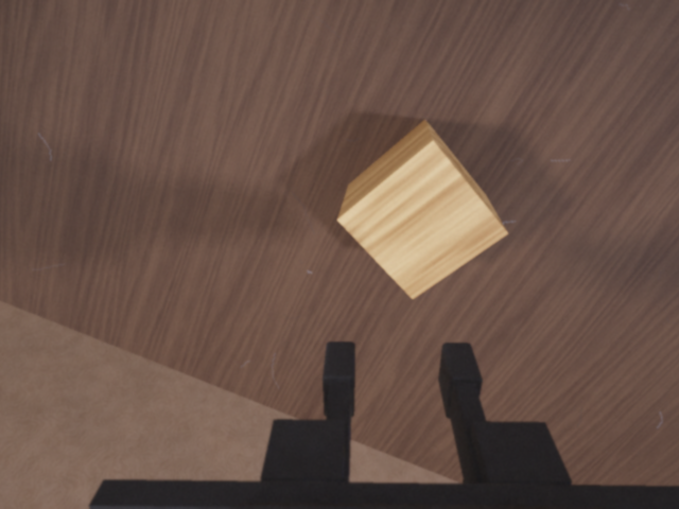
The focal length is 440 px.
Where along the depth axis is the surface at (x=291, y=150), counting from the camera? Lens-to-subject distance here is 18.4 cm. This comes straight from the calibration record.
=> 18.4 cm.
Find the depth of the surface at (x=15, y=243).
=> 22 cm.
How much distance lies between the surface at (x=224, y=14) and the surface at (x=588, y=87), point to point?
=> 13.7 cm.
